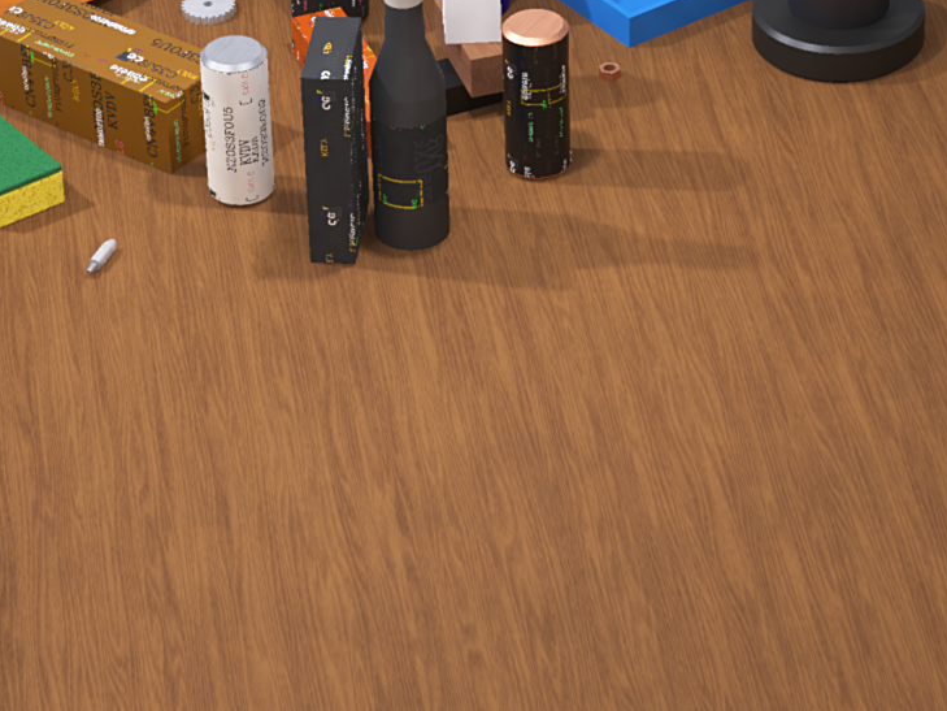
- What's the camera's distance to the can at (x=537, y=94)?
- 11.6 feet
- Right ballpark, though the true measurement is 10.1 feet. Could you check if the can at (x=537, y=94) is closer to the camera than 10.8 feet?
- Yes
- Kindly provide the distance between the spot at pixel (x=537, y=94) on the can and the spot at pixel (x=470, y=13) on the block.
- 0.4 feet
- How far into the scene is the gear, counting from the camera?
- 10.9 feet
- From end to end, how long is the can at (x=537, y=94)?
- 0.4 feet
